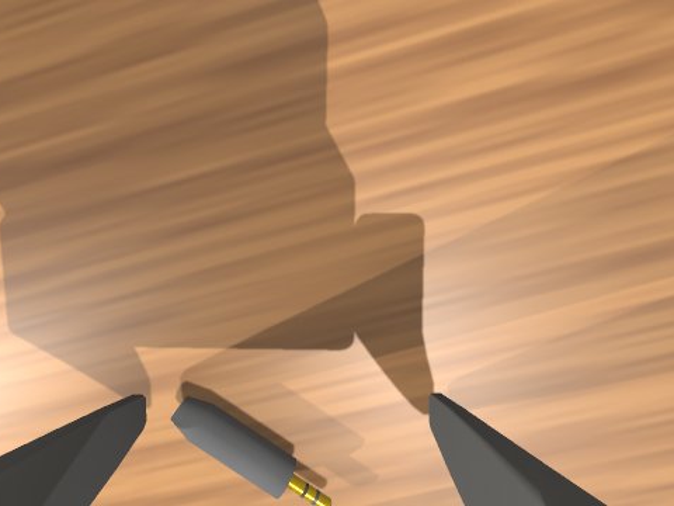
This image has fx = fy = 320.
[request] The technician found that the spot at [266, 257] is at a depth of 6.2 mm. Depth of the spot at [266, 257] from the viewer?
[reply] 6.2 mm can't be right. It looks like about 85 mm.
